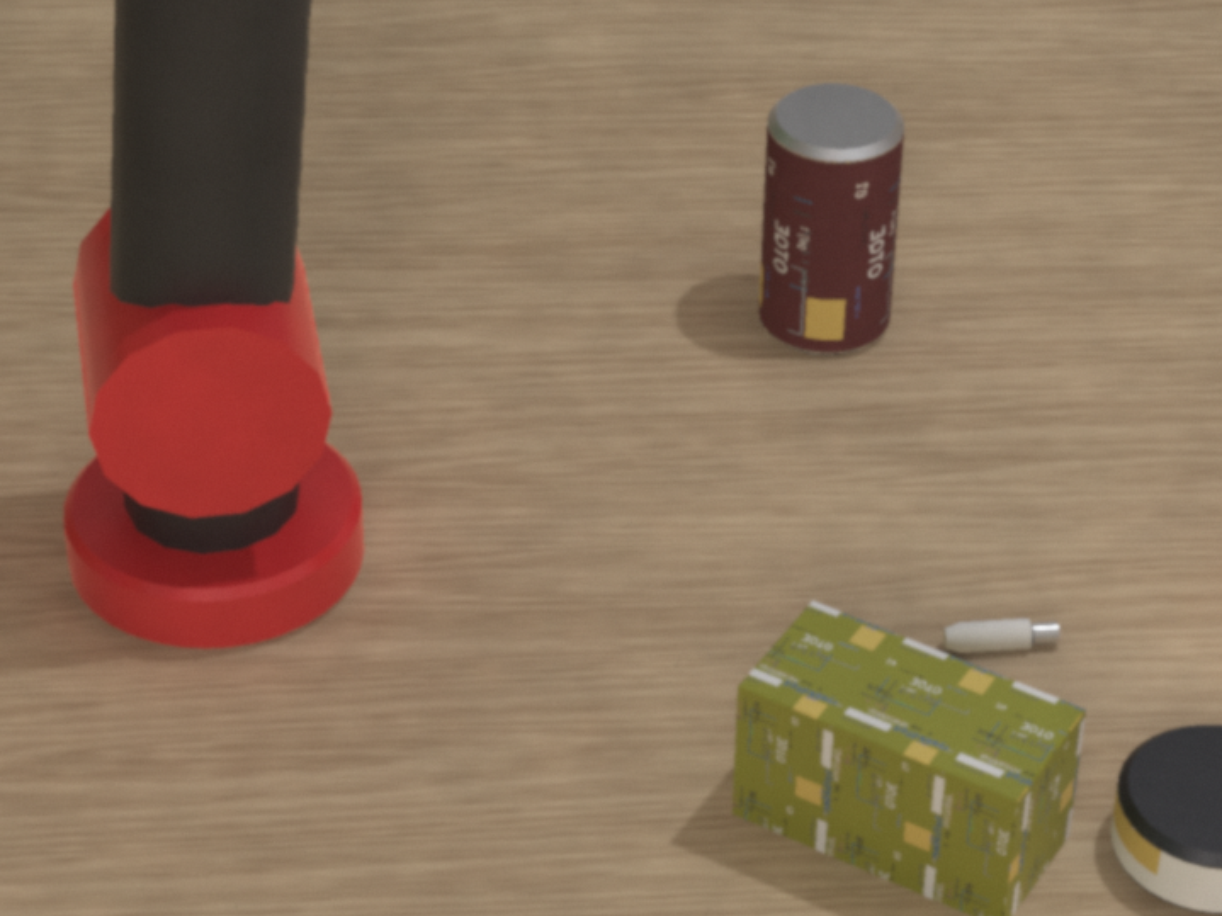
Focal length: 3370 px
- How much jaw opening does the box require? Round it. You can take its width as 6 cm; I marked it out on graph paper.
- 6 cm.
